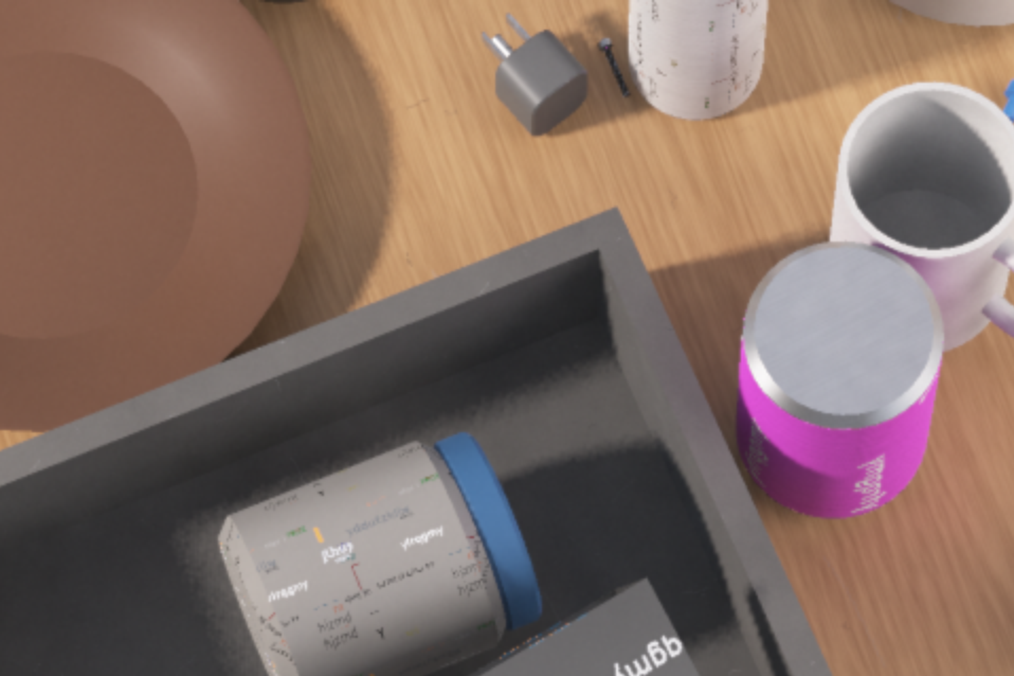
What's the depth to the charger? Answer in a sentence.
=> The charger sits about 2.18 m away.
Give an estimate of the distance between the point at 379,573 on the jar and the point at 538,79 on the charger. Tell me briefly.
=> About 0.23 m apart.
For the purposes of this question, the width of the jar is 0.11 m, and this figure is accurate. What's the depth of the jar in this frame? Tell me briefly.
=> Depth: 2.14 m.
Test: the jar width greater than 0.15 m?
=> no
